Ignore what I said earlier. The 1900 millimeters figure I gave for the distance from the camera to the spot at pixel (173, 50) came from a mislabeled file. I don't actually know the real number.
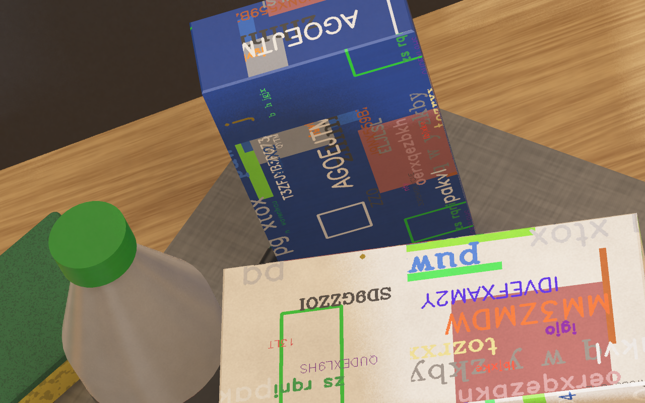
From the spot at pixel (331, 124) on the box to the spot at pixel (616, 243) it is 208 millimeters.
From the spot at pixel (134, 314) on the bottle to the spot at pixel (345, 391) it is 148 millimeters.
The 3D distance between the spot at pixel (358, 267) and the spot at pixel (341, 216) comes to 215 millimeters.
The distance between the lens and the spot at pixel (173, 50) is 1177 millimeters.
